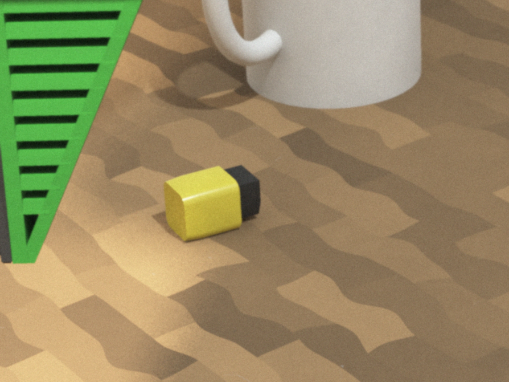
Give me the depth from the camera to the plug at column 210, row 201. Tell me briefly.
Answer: Roughly 634 millimetres from the viewpoint.
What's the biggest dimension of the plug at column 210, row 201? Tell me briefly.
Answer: 35 millimetres or so.
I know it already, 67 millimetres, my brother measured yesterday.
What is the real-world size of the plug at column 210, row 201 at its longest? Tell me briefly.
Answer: Using the given value, 67 millimetres.
